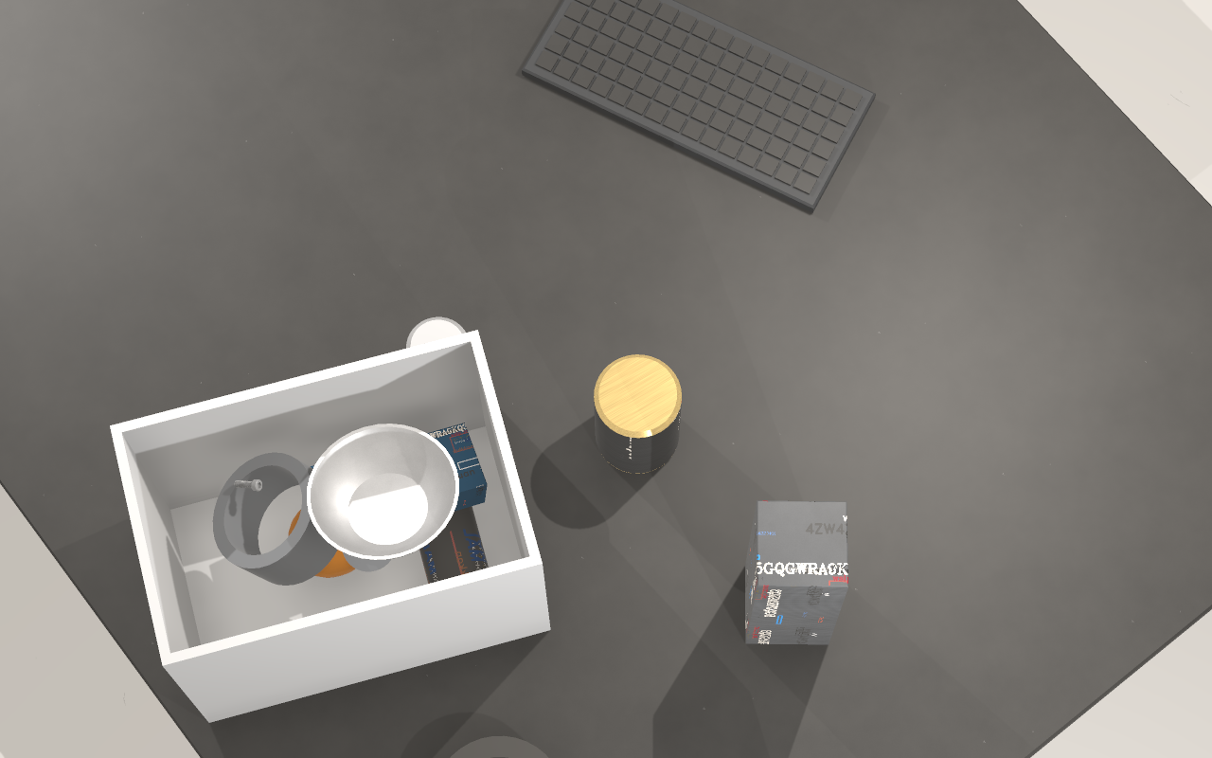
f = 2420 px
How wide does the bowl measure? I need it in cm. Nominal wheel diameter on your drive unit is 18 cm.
12 cm.
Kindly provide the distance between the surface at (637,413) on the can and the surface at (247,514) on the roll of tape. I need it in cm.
33 cm.
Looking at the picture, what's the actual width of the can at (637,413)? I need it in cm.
7 cm.
